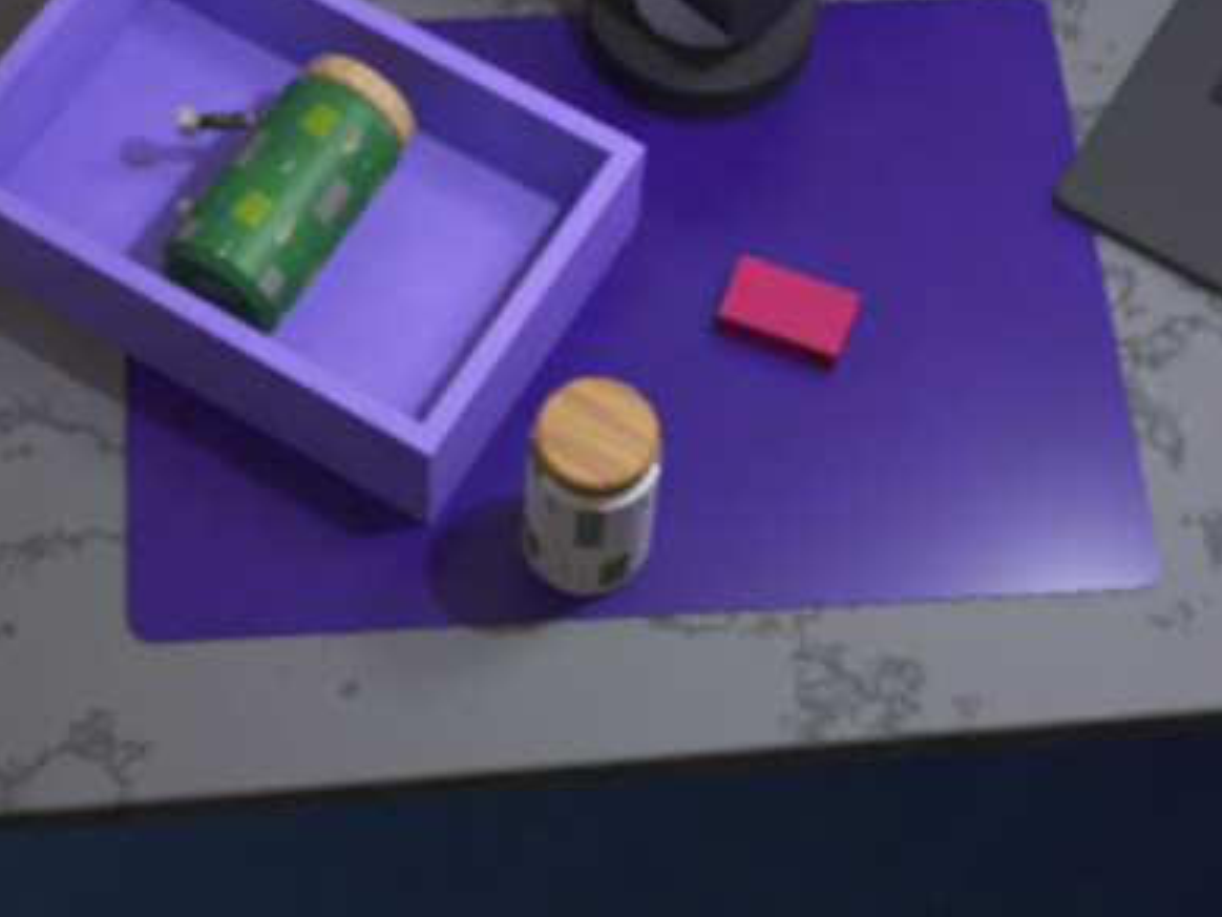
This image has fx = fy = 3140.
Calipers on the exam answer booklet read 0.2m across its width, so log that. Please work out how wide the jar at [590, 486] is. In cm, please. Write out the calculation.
Depth ≈ 142.4 cm
Endpoints: (526, 480), (652, 491)
Apparent size = √((652 - 526)² + (491 - 480)²) = 126 px
Actual size = depth × apparent size / focal length = 142.4 × 126 / 3140 = 5.7 cm
